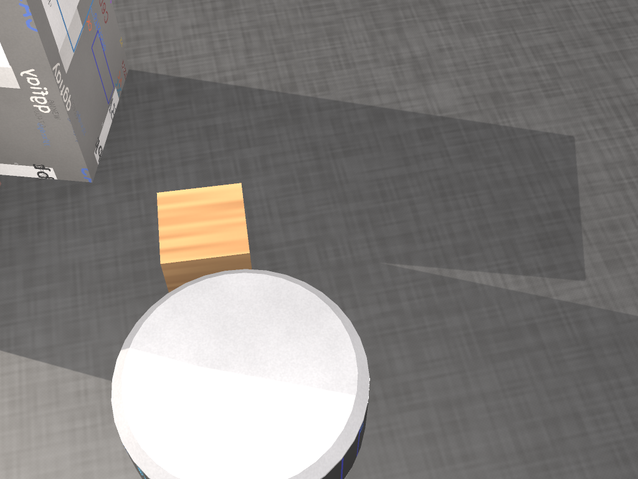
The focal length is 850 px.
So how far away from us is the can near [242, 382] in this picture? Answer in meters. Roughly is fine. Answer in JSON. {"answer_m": 0.28}
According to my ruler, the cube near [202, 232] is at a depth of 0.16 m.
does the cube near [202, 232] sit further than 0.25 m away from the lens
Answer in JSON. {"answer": false}
